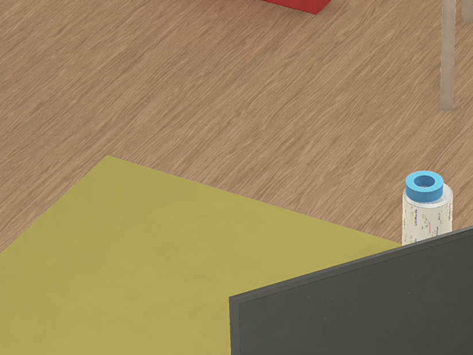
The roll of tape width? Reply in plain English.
The span of the roll of tape from edge to edge is 0.05 m.
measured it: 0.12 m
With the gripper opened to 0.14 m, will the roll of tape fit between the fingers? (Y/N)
Y
